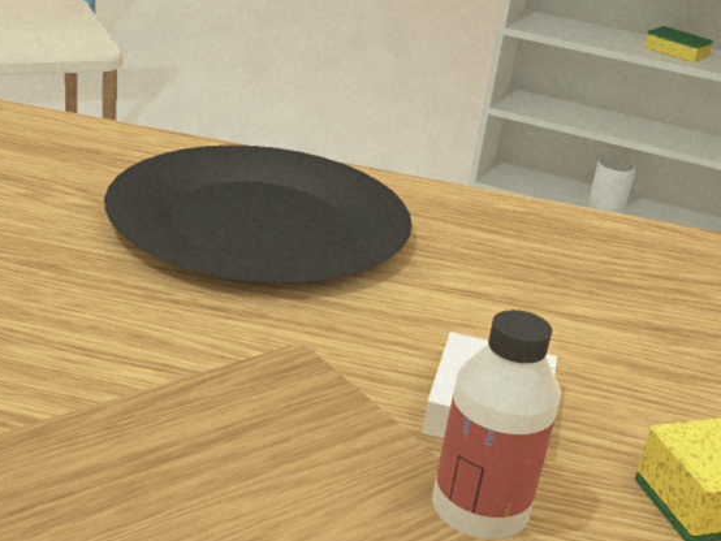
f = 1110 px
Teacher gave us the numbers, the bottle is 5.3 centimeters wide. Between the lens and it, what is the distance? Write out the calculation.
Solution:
Real size = 5.3 cm (given)
Edges: (449, 411), (550, 436)
Size in pixels = sqrt((550 - 449)^2 + (436 - 411)^2) = 104 px
Distance from the camera = focal length * real size / size in pixels = 1110 * 5.3 / 104 = 56.6 cm
